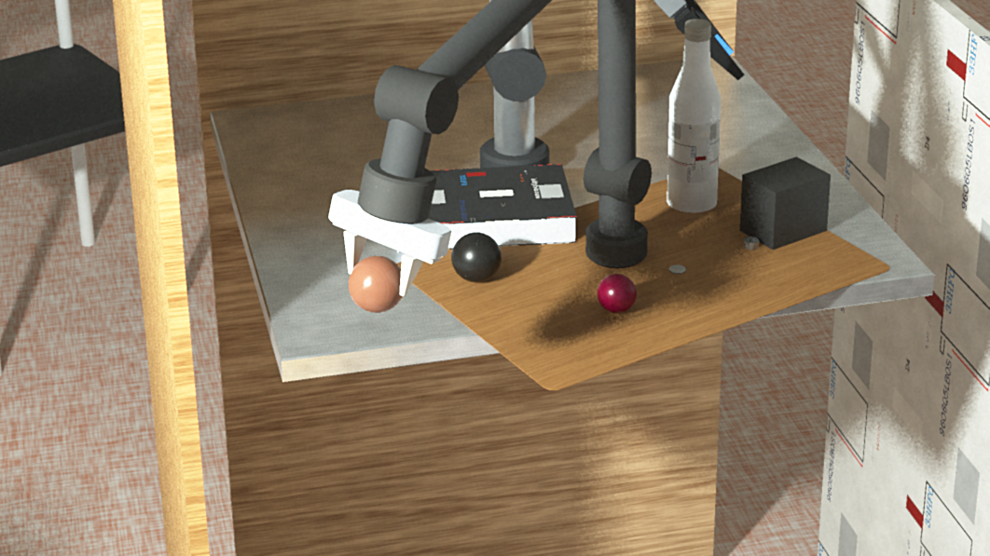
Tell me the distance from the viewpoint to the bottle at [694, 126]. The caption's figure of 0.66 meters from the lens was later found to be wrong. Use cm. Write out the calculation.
True size ≈ 5.9 cm
Edges: (669, 114), (719, 116)
Size in pixels = √((719 − 669)² + (116 − 114)²) = 50 px
Focal length ≈ 2020 px
Depth = focal length × true size ÷ size in pixels = 2020 × 5.9 ÷ 50 = 238.4 cm
